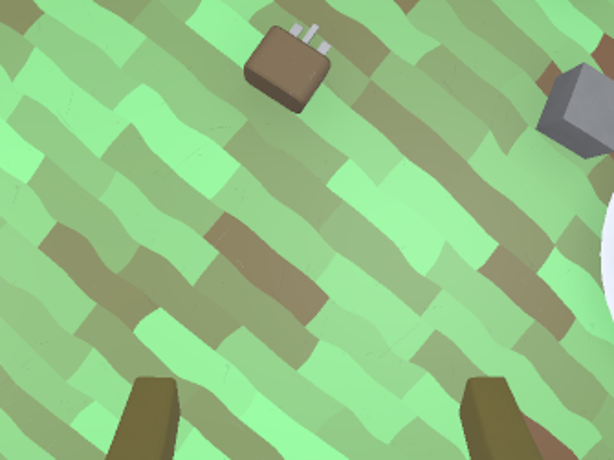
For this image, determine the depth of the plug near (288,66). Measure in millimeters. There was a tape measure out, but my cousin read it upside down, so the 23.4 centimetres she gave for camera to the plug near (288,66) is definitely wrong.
~401mm

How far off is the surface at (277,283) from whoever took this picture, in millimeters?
~440mm

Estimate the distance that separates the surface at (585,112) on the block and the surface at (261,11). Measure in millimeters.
~228mm

